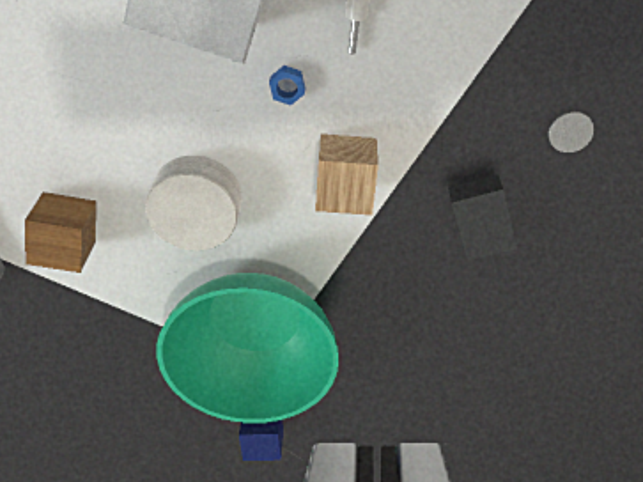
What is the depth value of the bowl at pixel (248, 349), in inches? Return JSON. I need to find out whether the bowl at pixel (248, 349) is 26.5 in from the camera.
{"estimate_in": 19.2}
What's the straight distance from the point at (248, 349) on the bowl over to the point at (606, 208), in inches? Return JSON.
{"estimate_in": 9.1}
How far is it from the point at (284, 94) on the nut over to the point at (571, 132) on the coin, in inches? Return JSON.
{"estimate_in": 5.9}
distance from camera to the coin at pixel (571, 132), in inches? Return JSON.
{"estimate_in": 15.7}
